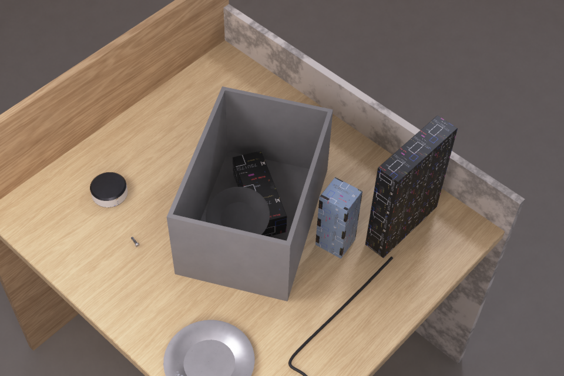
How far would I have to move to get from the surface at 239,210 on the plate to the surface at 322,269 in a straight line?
about 0.8 ft
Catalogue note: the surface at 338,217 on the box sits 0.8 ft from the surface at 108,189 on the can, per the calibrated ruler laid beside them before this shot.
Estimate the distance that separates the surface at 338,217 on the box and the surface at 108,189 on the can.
0.8 ft
